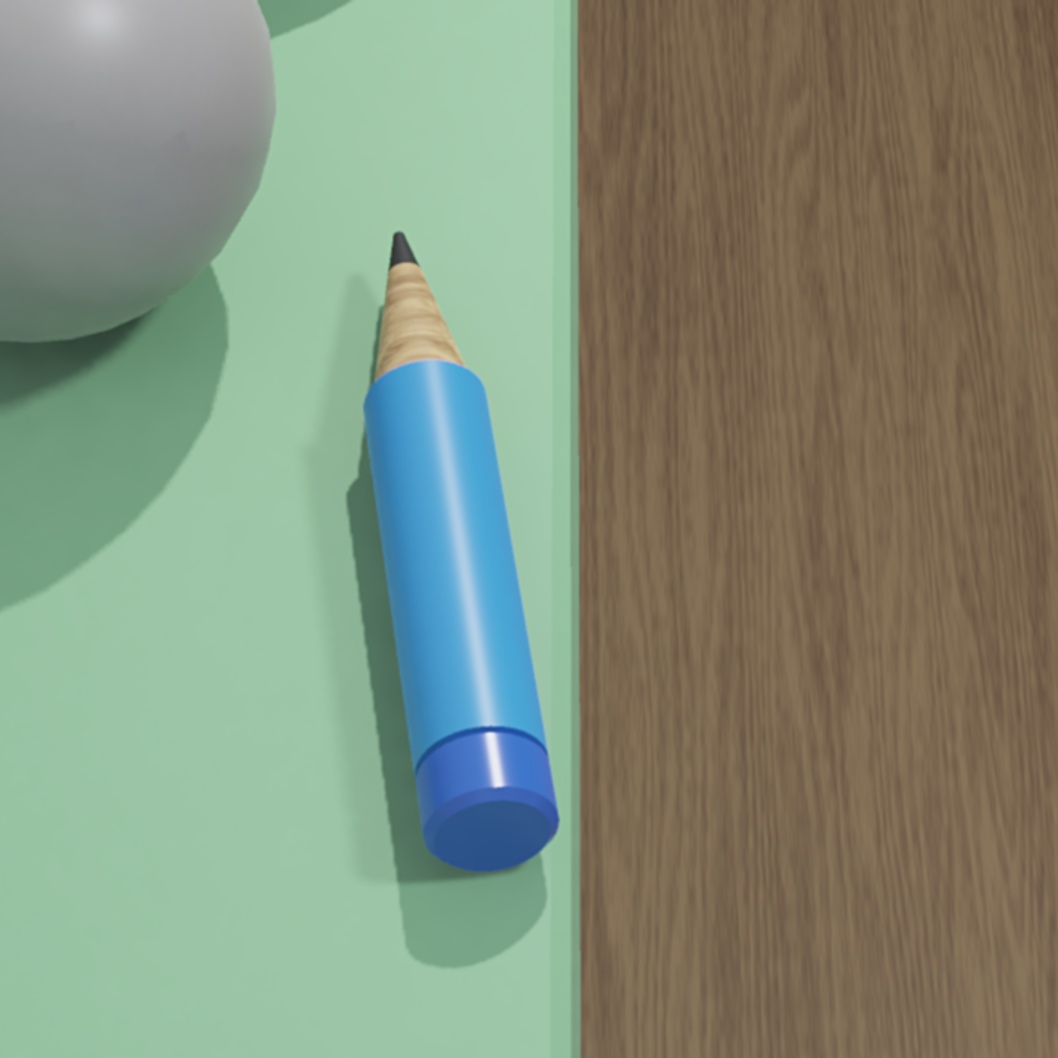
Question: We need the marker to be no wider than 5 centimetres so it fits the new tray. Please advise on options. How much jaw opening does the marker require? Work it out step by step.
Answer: Depth ~ 38.7 cm
Edges: (386, 561), (511, 540)
Size in pixels = sqrt((511 - 386)**2 + (561 - 540)**2) = 127 px
Focal length ~ 3630 px
True size = depth * size in pixels / focal length = 38.7 * 127 / 3630 = 1.4 cm
